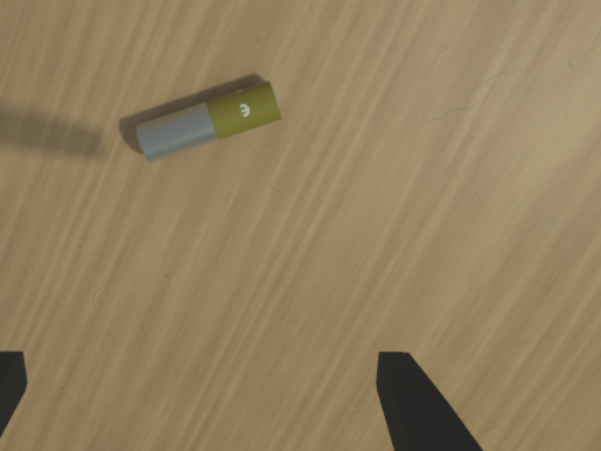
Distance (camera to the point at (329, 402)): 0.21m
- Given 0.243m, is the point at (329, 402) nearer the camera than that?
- Yep
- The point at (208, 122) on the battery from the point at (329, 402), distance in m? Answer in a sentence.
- The straight-line distance between the point at (208, 122) on the battery and the point at (329, 402) is 0.103m.
